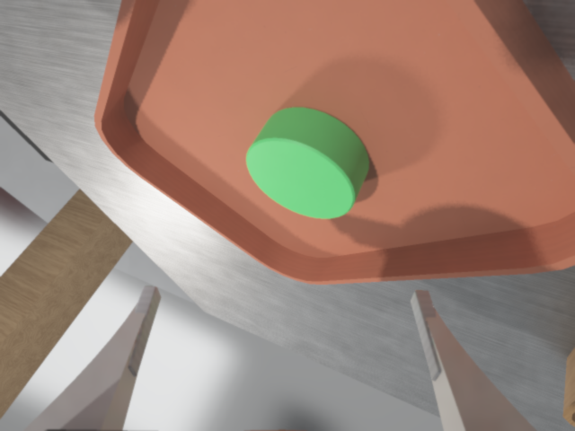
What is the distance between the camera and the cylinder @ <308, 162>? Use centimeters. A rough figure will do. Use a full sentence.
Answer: The distance between the lens and the cylinder @ <308, 162> is 15 centimeters.
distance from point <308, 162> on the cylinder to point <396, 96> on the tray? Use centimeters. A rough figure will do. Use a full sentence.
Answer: The segment joining point <308, 162> on the cylinder and point <396, 96> on the tray has a length of 4 centimeters.
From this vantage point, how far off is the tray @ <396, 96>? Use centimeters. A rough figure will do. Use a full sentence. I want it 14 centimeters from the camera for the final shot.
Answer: The depth of the tray @ <396, 96> is 13 centimeters.
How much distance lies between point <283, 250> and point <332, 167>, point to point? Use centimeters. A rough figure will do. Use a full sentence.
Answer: Measured in 3D, the distance from point <283, 250> to point <332, 167> is 15 centimeters.
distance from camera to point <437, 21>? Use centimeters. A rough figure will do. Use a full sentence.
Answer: The distance between the lens and point <437, 21> is 10 centimeters.
